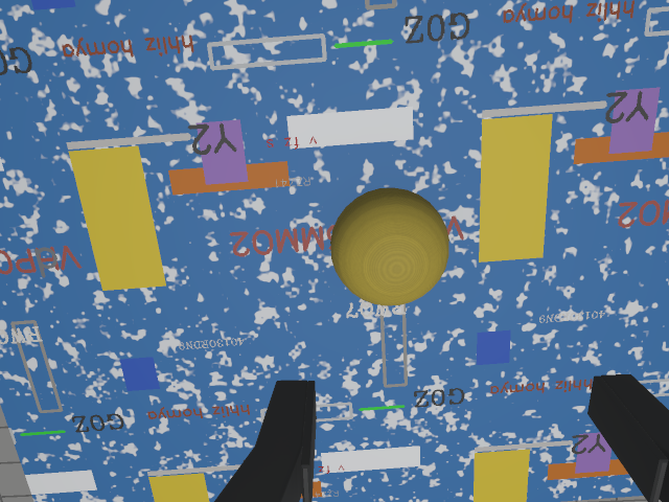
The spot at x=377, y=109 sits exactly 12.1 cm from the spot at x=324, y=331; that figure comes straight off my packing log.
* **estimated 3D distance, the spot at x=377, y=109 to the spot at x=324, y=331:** 12.1 cm
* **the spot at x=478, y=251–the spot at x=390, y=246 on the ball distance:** 7.8 cm
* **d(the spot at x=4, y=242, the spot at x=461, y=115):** 23.6 cm
